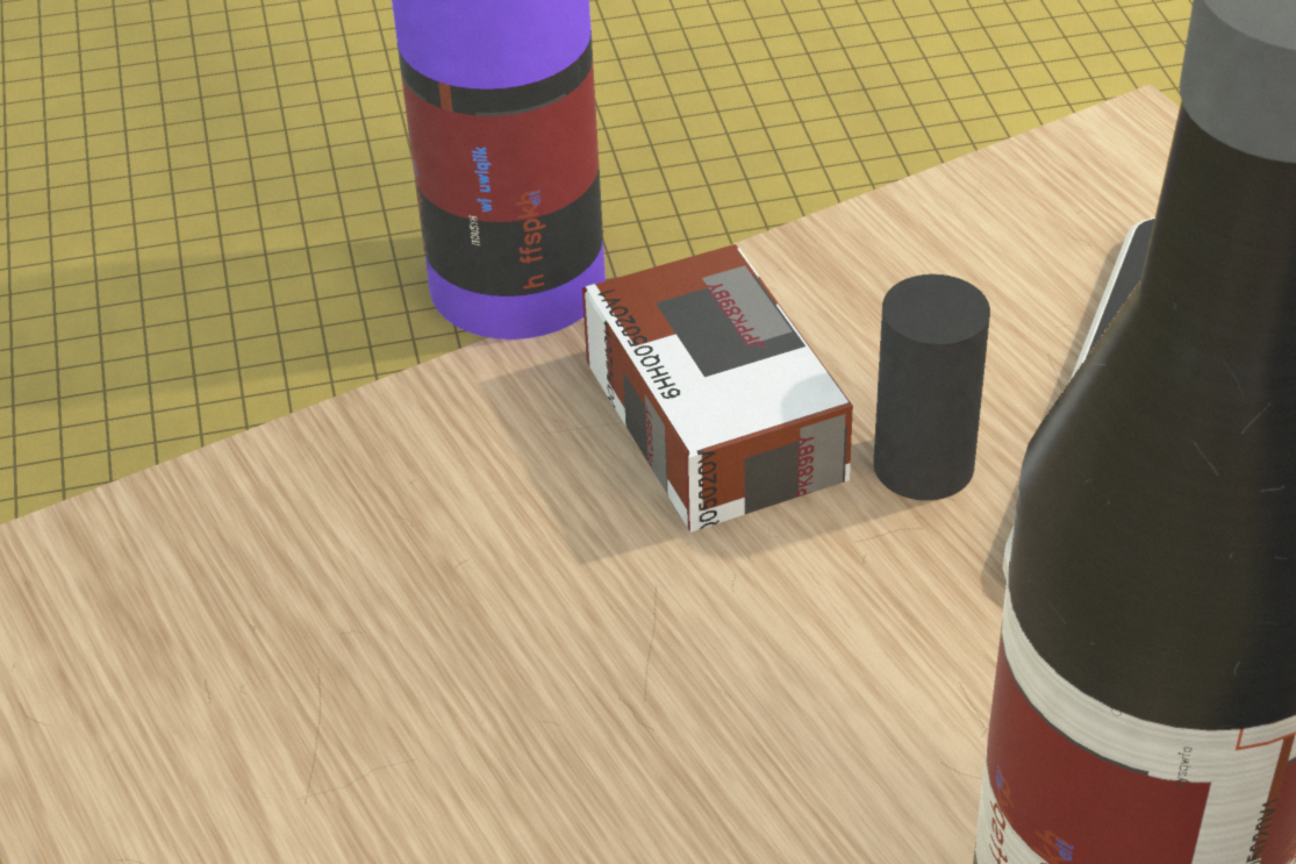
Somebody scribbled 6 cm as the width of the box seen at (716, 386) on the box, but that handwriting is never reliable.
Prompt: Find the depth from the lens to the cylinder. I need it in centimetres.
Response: Approximately 51.7 cm.

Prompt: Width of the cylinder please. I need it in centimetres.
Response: About 2.5 cm.

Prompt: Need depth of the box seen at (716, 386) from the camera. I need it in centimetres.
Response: Roughly 53.4 cm from the viewpoint.

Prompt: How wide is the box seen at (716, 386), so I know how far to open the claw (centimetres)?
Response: Somewhere near 4.9 cm.

